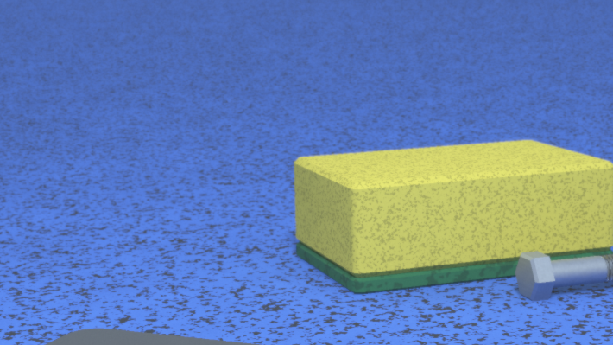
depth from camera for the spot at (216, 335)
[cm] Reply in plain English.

Seen from the camera, the spot at (216, 335) lies at a depth of 43.7 cm.

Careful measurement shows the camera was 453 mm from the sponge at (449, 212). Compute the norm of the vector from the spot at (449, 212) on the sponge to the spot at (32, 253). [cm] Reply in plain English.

Measured in 3D, the distance from the spot at (449, 212) on the sponge to the spot at (32, 253) is 17 cm.

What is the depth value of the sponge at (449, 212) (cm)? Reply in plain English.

Seen from the camera, the sponge at (449, 212) lies at a depth of 45.3 cm.

